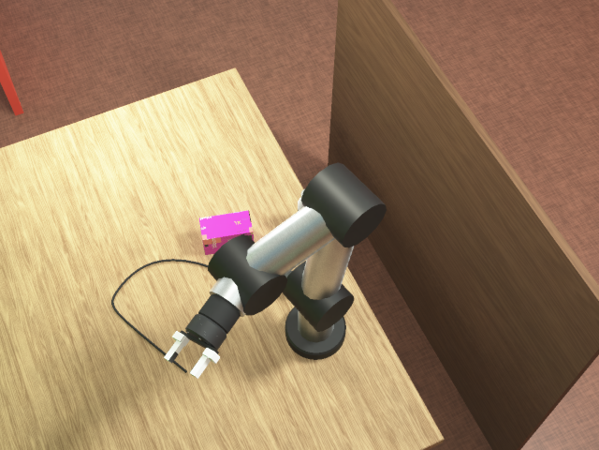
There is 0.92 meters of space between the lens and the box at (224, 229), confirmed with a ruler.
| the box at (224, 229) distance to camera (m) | 0.92 |
